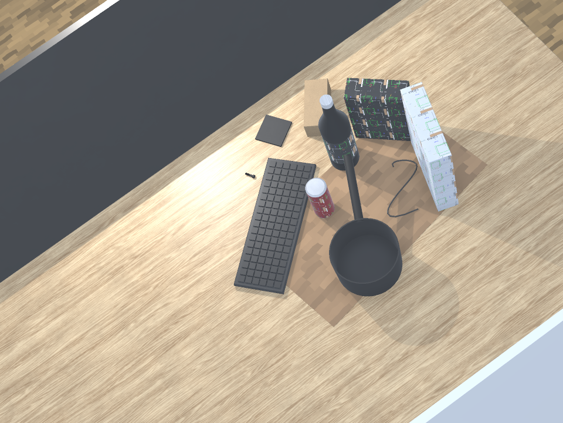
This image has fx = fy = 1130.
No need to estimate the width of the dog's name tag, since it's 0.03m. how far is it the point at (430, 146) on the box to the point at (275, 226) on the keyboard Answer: 0.49m
